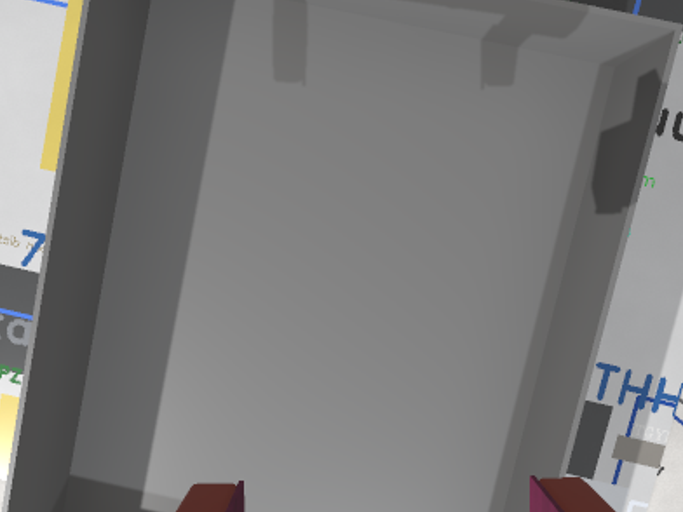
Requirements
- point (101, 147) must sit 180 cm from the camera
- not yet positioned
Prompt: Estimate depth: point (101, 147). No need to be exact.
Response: 28 cm.

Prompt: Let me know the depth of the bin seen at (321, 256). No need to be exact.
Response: 30 cm.

